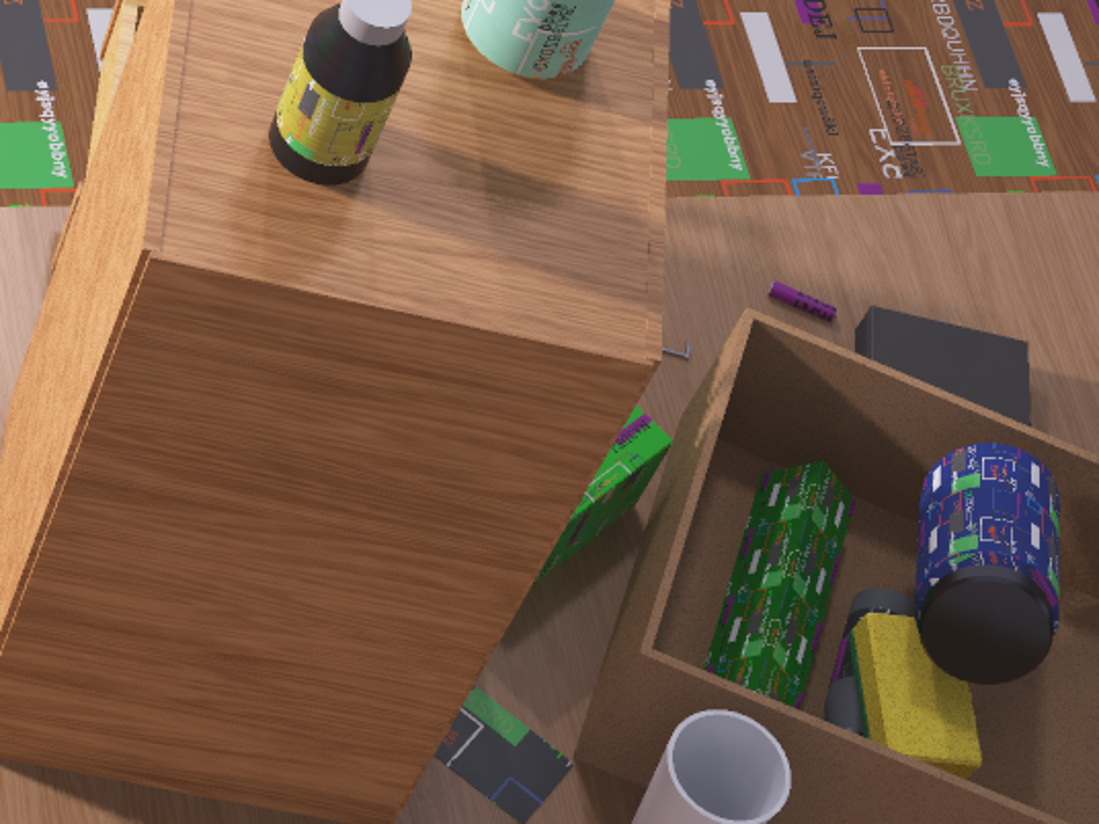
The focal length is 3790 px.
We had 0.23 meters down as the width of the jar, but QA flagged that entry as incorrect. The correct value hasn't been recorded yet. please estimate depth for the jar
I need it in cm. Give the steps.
True size: about 8.0 cm
Endpoints: (917, 563), (1059, 563)
Size in the image = 1059 - 917 = 142 px
Depth = focal length * true size / size in the image = 3790 * 8.0 / 142 = 213.5 cm
